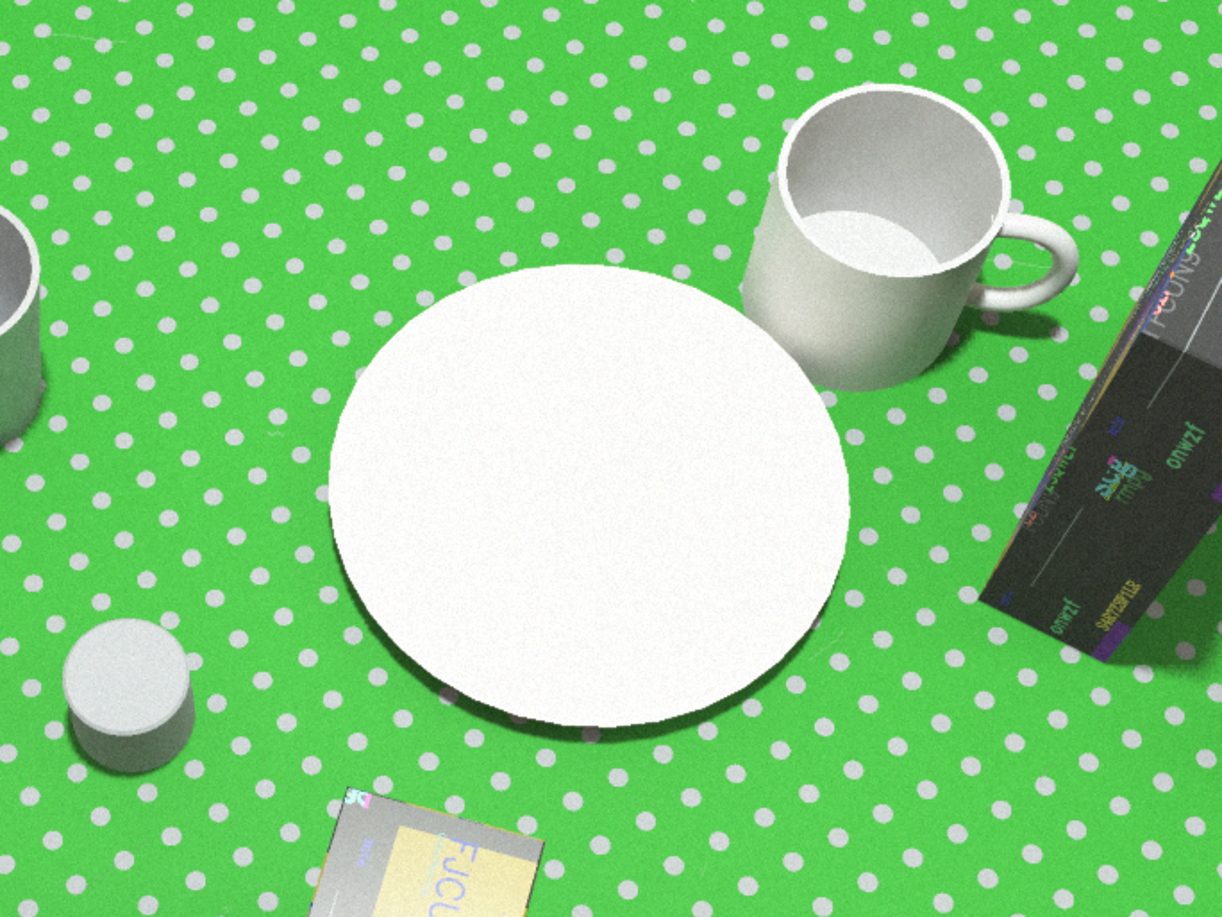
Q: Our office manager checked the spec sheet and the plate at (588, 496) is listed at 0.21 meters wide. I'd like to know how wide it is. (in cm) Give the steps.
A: Actual size ≈ 21.0 cm (your figure)
There's nothing to calculate: the width is 21.0 cm.
